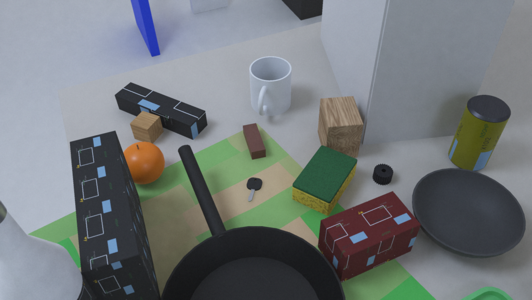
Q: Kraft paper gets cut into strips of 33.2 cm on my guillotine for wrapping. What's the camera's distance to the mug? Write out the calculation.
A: True span: about 11.7 cm
Edge pixels: (270, 56), (270, 115)
Span in the image = 115 - 56 = 59 px
Focal length: about 450 px
Depth = focal length * true span / span in the image = 450 * 11.7 / 59 = 89.2 cm
